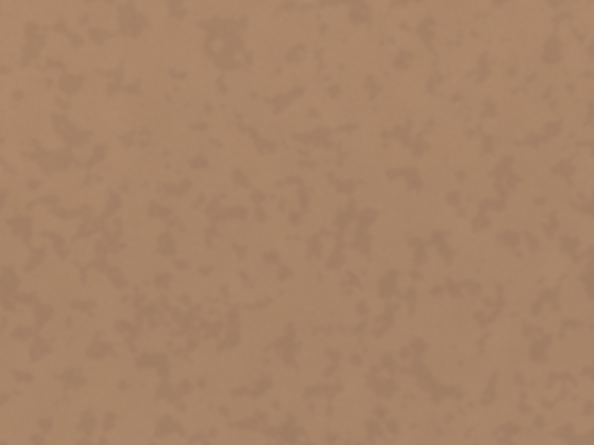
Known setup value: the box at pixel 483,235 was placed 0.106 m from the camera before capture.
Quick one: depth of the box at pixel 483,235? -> 0.106 m.
